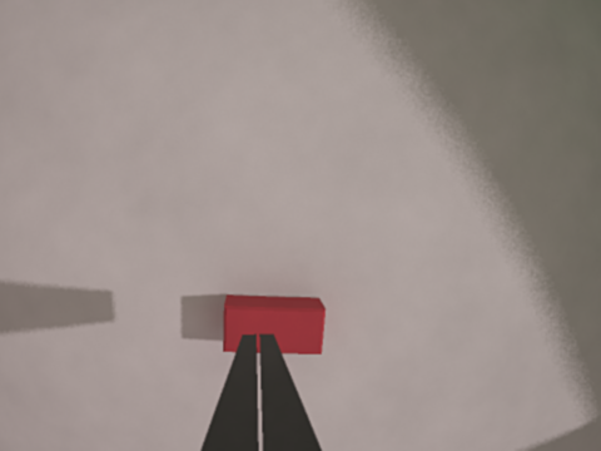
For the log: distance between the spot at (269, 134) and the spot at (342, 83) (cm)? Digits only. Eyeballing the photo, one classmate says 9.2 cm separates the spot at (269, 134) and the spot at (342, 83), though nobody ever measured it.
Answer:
4.8
